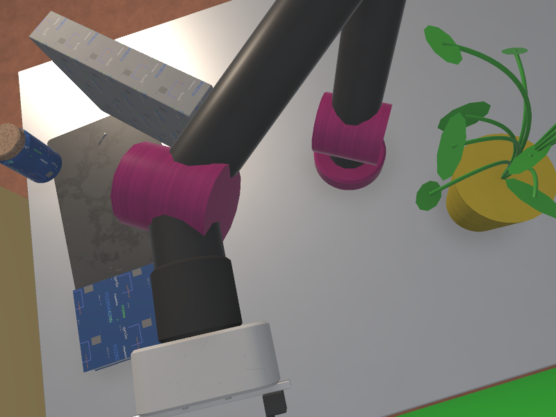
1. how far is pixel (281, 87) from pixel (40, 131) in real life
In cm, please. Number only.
59.2
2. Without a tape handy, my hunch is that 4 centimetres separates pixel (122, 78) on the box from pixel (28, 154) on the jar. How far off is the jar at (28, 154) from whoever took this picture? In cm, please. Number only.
63.7
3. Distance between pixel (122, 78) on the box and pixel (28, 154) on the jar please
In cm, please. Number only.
23.9
